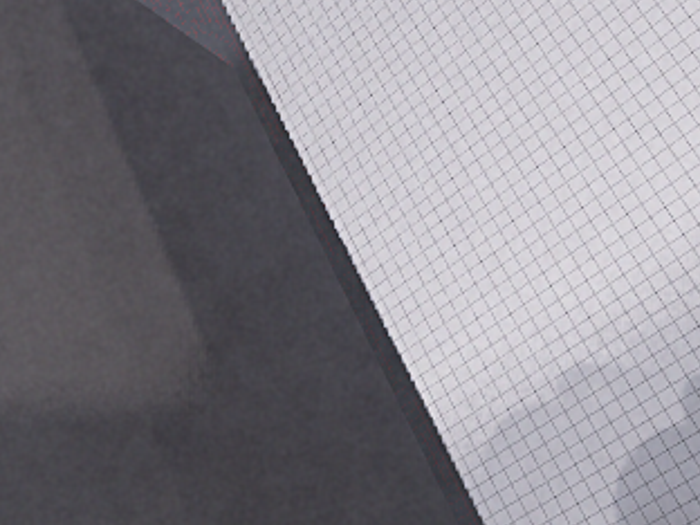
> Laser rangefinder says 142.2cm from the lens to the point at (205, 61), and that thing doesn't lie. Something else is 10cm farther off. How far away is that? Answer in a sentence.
It works out to 152.2cm.
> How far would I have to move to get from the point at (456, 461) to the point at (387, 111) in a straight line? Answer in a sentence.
The 3D distance between the point at (456, 461) and the point at (387, 111) comes to 19.8cm.
